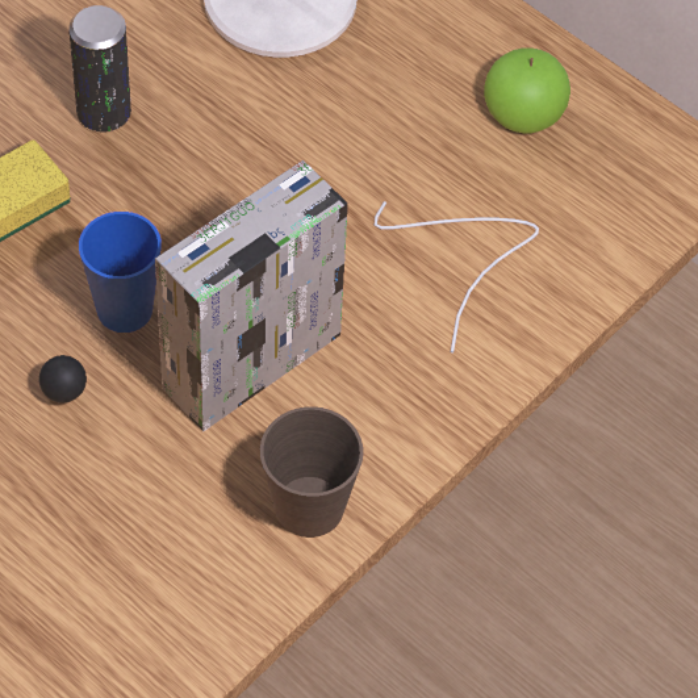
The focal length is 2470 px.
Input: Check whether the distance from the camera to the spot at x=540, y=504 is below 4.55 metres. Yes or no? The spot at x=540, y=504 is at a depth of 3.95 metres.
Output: Yes
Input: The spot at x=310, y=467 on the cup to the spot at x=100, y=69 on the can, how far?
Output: It comes to 0.58 metres.
